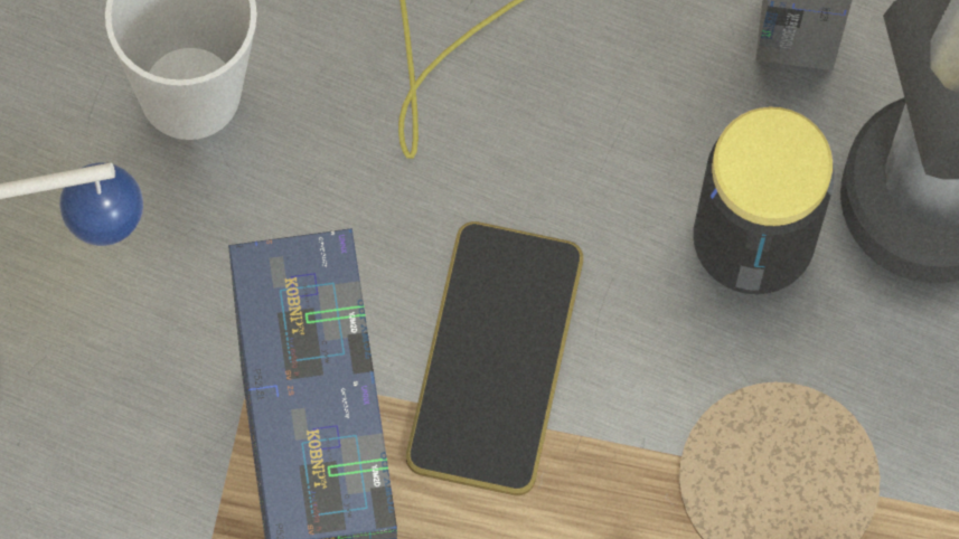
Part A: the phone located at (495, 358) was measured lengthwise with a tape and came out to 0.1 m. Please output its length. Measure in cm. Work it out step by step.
Actual span ~ 10.0 cm, as given
No estimate is needed, so the answer is 10.0 cm.
